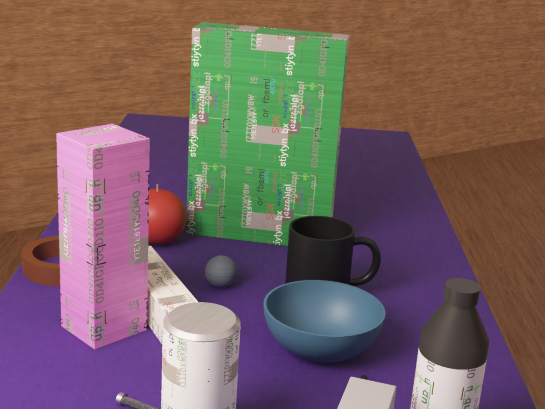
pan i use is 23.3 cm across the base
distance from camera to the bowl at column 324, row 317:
98.5 cm
